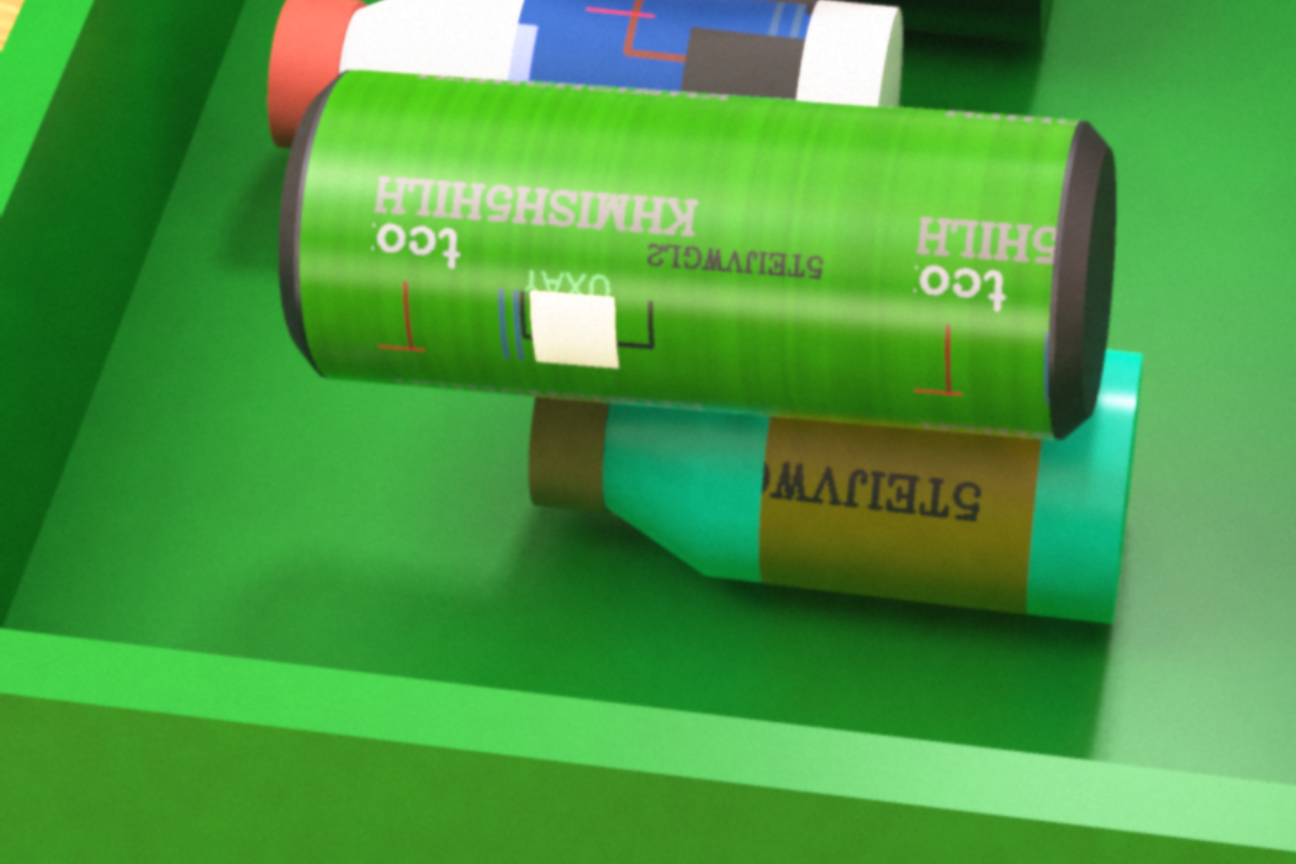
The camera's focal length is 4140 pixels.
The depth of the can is 0.668 meters.
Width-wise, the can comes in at 0.052 meters.
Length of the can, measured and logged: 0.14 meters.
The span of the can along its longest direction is 0.14 meters.
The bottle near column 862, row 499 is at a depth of 0.72 meters.
